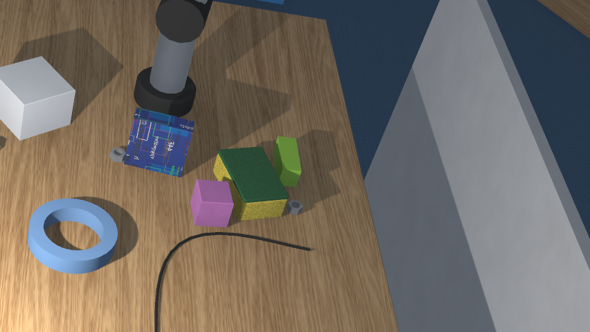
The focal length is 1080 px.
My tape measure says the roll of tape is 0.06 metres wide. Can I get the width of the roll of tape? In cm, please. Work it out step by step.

Physical size ≈ 6.0 cm (given)
Answer: 6.0 cm
